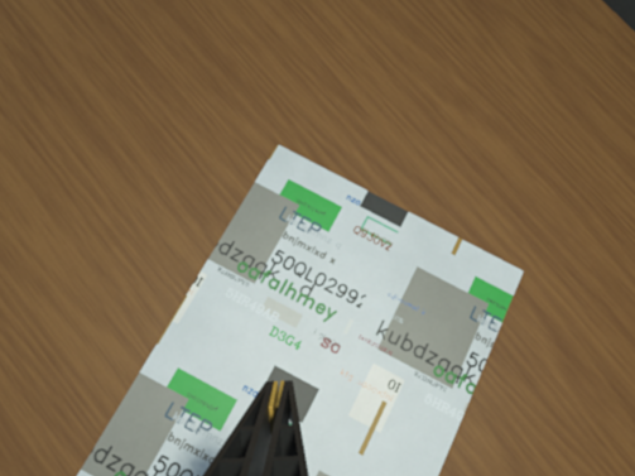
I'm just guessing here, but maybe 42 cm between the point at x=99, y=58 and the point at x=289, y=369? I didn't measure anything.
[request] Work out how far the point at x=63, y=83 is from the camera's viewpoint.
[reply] 45.7 cm
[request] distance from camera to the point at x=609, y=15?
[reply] 51.6 cm
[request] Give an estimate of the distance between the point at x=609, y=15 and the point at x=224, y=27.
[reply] 33.5 cm
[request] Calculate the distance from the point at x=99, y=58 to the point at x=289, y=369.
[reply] 28.2 cm
